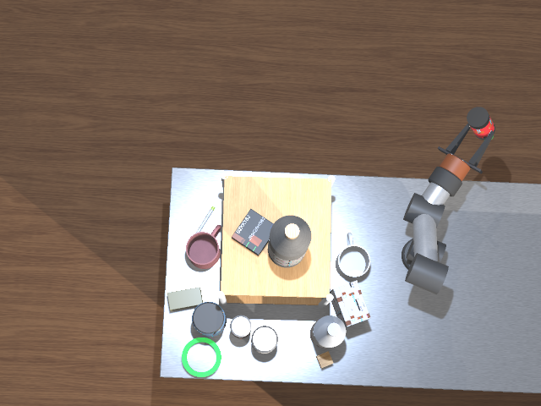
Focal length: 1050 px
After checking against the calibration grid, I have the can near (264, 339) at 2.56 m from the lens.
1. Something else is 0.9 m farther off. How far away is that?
3.46 m
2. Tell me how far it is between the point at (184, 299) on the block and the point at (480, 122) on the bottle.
roughly 0.85 m
